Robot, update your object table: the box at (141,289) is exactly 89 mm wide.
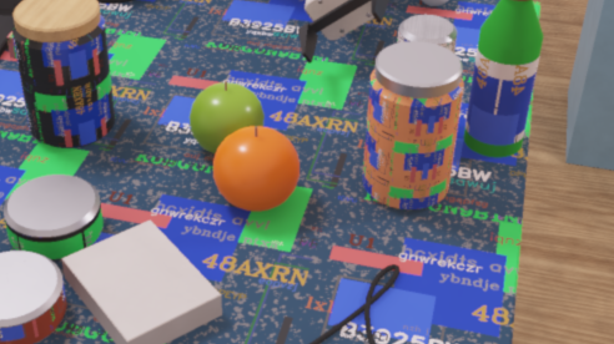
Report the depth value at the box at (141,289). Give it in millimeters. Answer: 774 mm
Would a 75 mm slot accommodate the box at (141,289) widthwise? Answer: No
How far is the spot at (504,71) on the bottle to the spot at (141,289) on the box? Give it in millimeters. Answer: 389 mm
